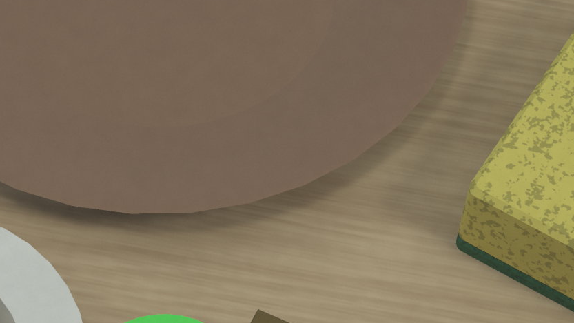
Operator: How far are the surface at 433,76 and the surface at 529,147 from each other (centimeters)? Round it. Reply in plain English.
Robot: Straight-line distance, the surface at 433,76 to the surface at 529,147: 5 centimeters.
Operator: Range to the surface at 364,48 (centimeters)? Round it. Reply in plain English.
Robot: The surface at 364,48 has a depth from the camera of 57 centimeters.
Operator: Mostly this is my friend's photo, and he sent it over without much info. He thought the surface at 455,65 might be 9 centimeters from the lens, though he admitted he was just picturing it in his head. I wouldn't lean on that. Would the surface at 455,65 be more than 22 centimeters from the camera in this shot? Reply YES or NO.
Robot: YES
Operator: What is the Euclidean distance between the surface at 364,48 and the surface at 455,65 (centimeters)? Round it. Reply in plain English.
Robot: As the crow flies, the surface at 364,48 to the surface at 455,65 is 4 centimeters.
